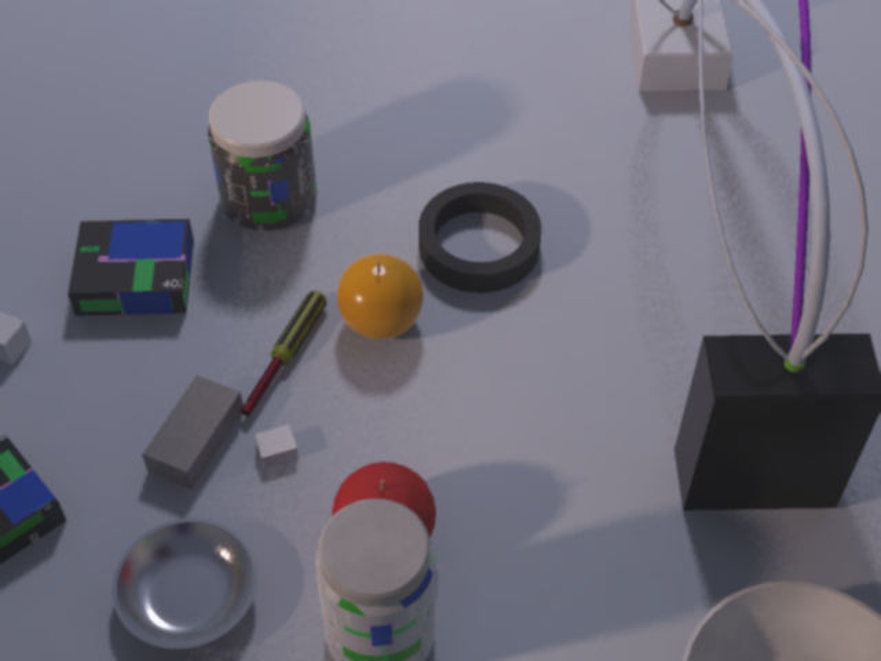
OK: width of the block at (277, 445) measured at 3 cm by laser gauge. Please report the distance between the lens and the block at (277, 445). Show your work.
True span = 3.0 cm (from the question)
Opposite edges: (259, 451), (293, 440)
Span in pixels = sqrt((293 - 259)^2 + (451 - 440)^2) = 36 px
Focal length ≈ 1360 px
Distance = focal length * true span / span in pixels = 1360 * 3.0 / 36 = 113.3 cm
